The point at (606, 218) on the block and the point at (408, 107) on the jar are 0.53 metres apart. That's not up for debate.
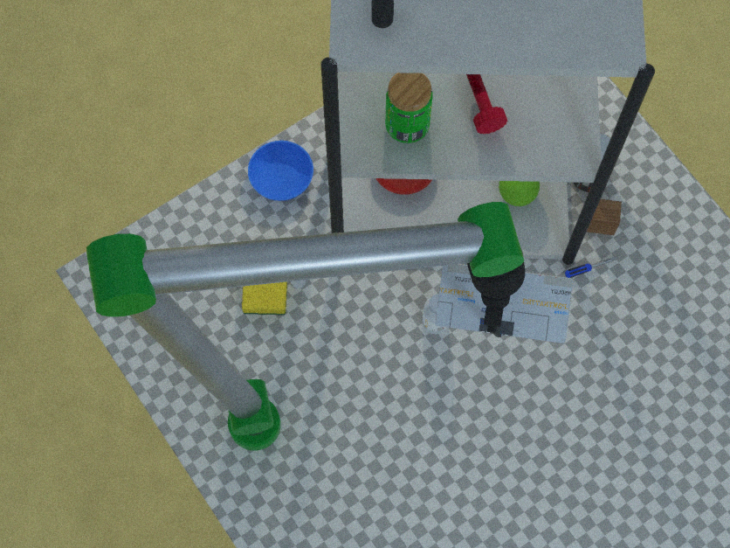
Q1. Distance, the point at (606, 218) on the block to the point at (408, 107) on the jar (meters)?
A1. 0.53

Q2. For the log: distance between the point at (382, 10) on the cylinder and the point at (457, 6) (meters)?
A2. 0.11

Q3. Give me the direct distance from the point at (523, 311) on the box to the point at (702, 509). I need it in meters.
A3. 0.56

